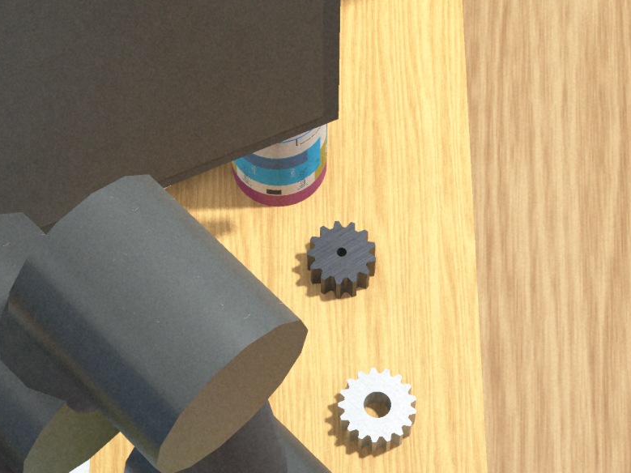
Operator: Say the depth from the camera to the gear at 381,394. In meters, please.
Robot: The distance between the lens and the gear at 381,394 is 1.012 metres.
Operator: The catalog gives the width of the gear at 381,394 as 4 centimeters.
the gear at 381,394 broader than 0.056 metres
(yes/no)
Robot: no
